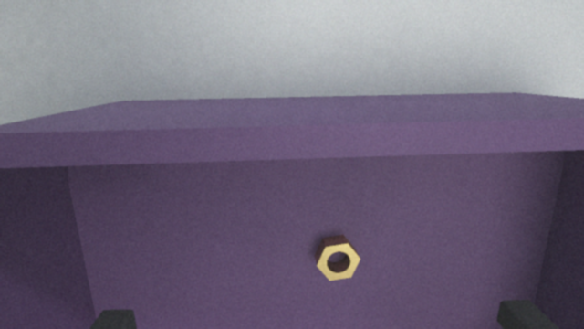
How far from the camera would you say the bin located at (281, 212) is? 170 mm
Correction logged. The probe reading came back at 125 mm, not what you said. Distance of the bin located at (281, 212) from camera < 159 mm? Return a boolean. true
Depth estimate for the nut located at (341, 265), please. 129 mm
